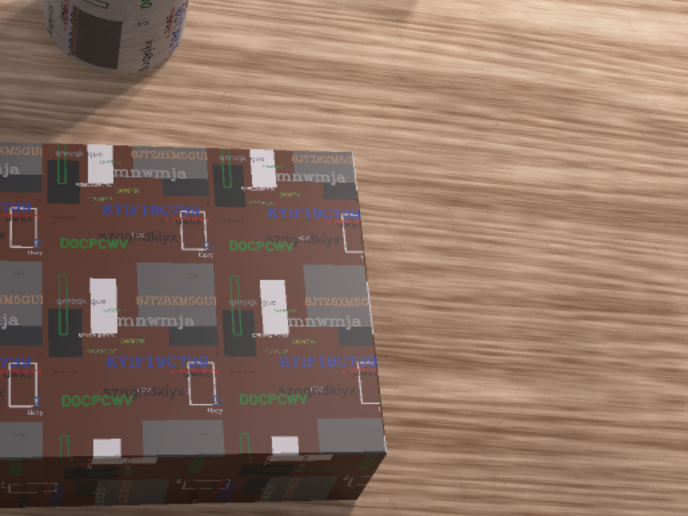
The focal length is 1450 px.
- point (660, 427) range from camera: 73.6cm.
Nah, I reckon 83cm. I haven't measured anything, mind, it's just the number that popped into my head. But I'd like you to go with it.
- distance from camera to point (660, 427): 73.6cm.
